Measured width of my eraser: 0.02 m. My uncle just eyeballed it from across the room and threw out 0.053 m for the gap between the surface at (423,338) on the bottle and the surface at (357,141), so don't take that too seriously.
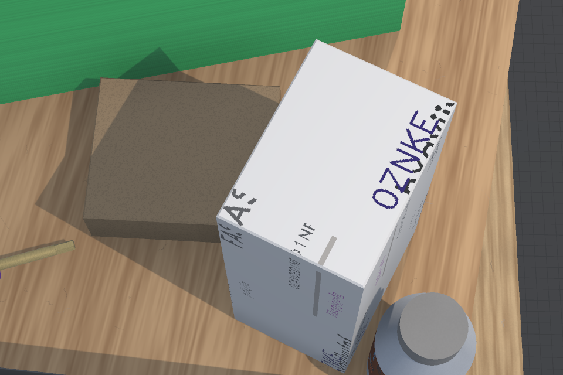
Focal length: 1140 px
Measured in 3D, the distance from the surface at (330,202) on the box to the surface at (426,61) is 0.23 m.
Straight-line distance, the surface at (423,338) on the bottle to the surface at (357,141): 0.098 m.
